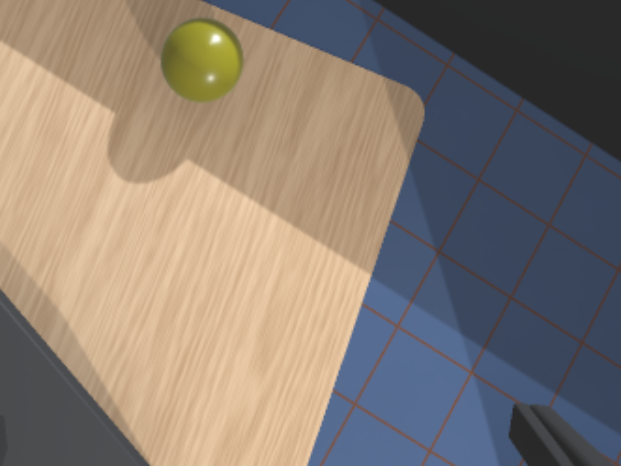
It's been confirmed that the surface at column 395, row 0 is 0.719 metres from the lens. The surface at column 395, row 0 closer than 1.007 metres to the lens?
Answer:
yep
